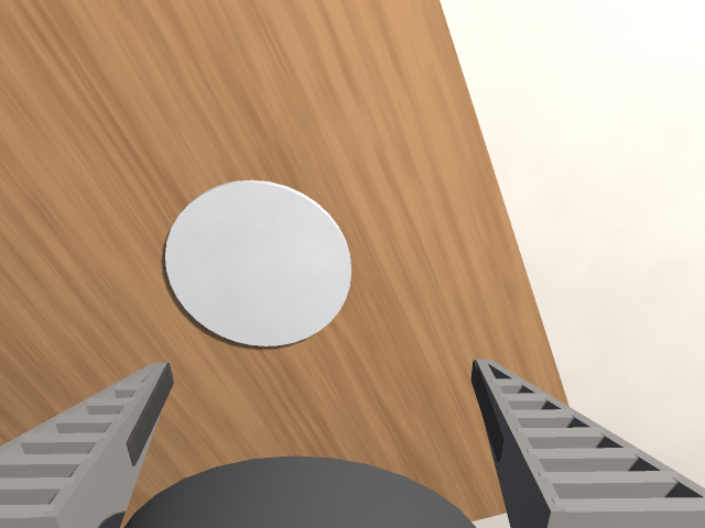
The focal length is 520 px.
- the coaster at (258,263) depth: 28.3 cm
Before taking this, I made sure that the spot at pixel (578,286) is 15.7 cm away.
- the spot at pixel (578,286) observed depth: 15.7 cm
